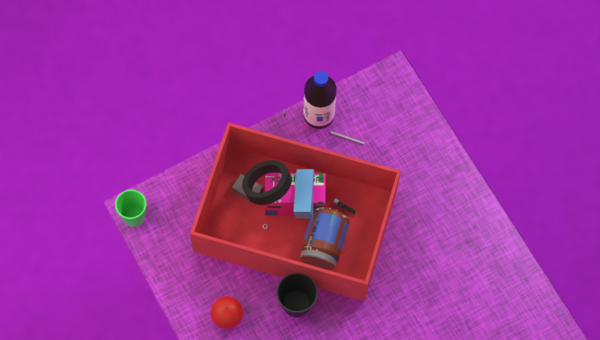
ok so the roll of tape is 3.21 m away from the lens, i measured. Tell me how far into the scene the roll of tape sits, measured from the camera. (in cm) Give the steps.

Depth = 321.0 cm, as given
There's nothing to calculate: the depth is 321.0 cm.
